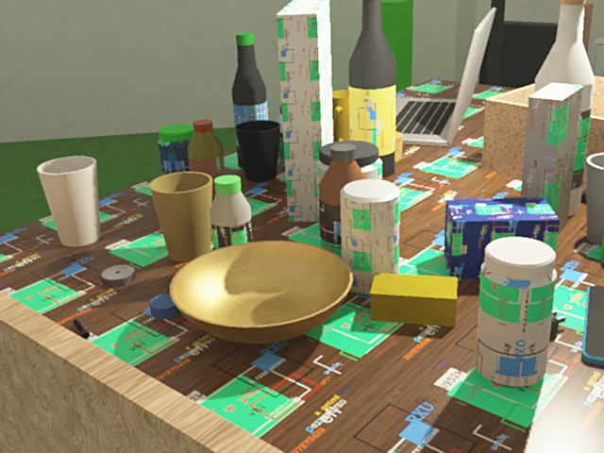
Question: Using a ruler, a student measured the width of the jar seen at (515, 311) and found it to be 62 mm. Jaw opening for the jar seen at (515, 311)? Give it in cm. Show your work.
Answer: True span = 6.2 cm (your figure)
No estimate is needed, so the answer is 6.2 cm.
